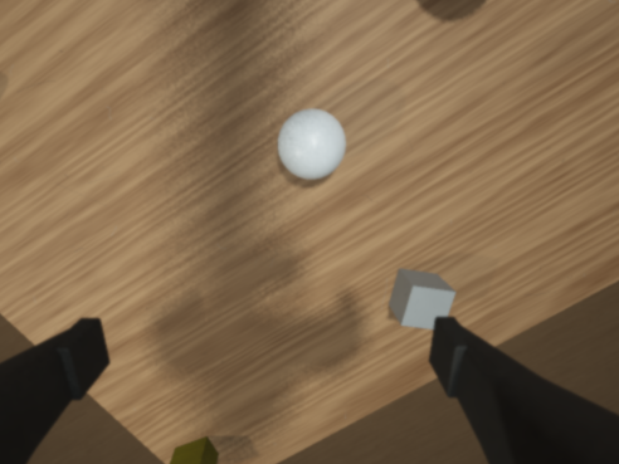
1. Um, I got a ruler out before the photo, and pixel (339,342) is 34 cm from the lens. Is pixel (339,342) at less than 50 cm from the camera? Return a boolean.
true
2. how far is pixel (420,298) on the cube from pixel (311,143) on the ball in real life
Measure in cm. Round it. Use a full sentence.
The direct distance between pixel (311,143) on the ball and pixel (420,298) on the cube works out to 16 cm.
